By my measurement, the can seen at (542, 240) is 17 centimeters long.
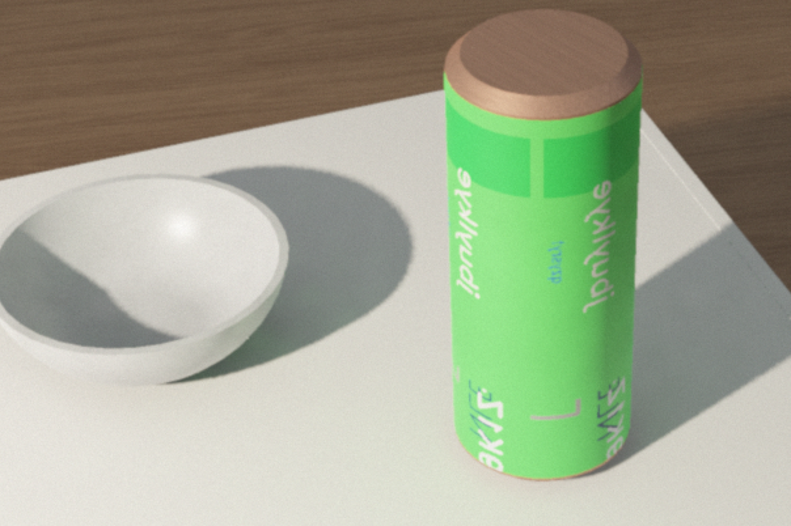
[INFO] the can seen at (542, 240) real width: 6.3 centimeters
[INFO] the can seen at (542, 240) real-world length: 17 centimeters
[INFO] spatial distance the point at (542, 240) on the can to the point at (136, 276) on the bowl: 22.8 centimeters
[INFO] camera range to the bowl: 85.8 centimeters
